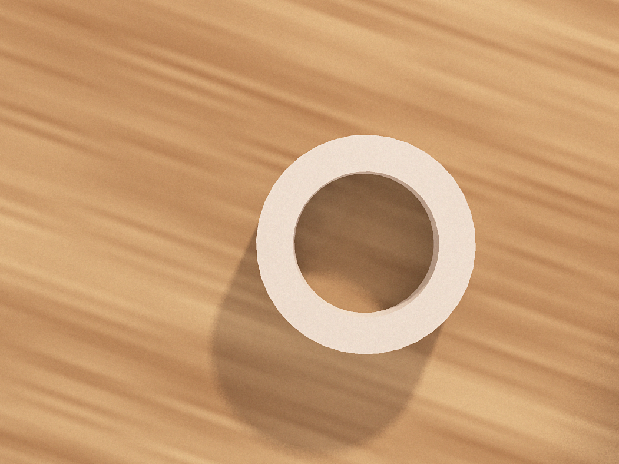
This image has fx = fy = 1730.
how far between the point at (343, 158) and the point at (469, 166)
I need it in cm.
3.5 centimeters.
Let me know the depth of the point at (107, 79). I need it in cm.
39.6 centimeters.
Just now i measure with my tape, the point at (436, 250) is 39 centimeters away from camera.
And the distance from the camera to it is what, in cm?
39 centimeters.
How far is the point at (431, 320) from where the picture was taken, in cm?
38.1 centimeters.
